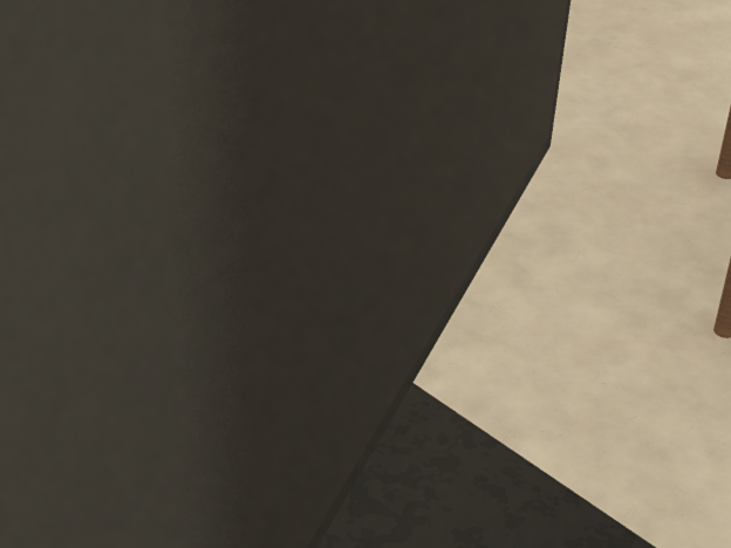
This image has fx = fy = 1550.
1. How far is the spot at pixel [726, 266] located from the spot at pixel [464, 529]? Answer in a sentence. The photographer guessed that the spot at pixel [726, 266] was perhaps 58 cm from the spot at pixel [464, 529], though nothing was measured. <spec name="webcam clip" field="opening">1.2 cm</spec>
Taking depth into account, the spot at pixel [726, 266] and the spot at pixel [464, 529] are 146.9 cm apart.
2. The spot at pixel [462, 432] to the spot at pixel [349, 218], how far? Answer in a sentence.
The spot at pixel [462, 432] and the spot at pixel [349, 218] are 34.2 cm apart.
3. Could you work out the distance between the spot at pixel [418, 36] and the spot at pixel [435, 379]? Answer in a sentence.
The spot at pixel [418, 36] and the spot at pixel [435, 379] are 144.1 cm apart.
